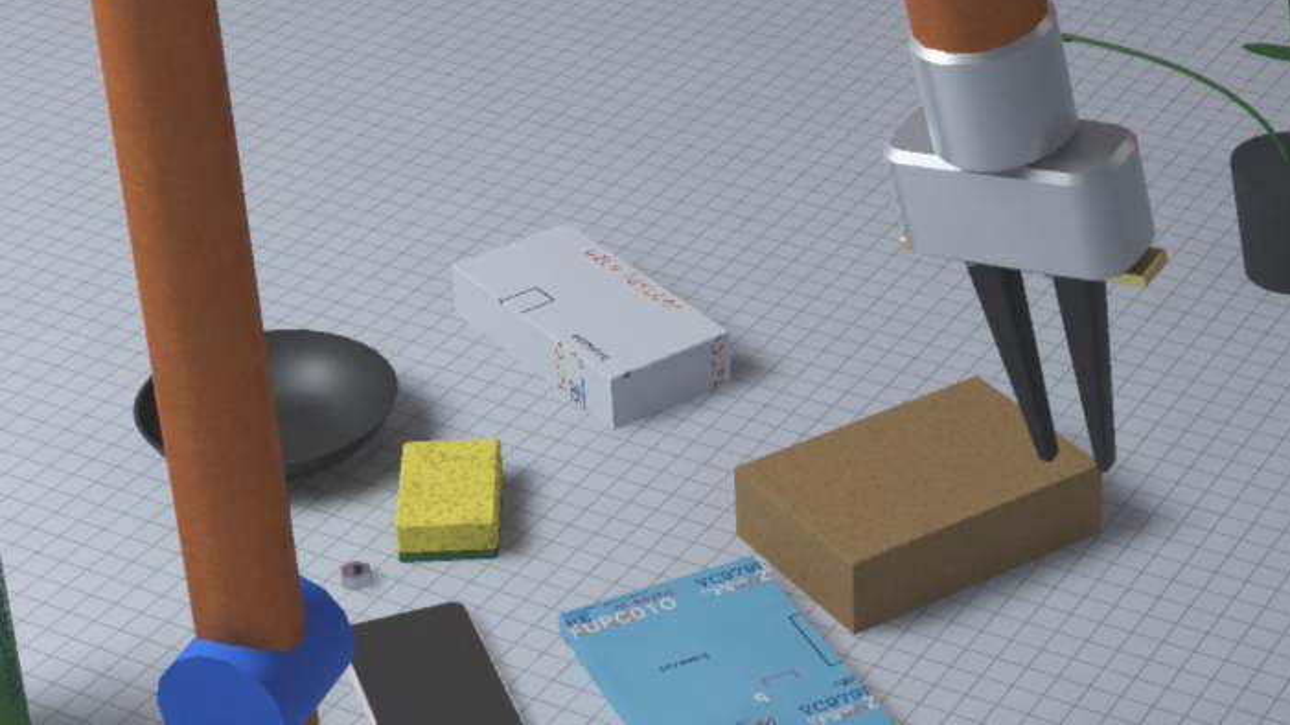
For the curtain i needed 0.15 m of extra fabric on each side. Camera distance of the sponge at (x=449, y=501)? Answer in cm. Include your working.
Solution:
True size ≈ 5.9 cm
Edges: (398, 500), (501, 500)
Size in the image = 501 - 398 = 103 px
Focal length ≈ 3160 px
Depth = focal length · true size / size in the image = 3160 · 5.9 / 103 = 181.0 cm
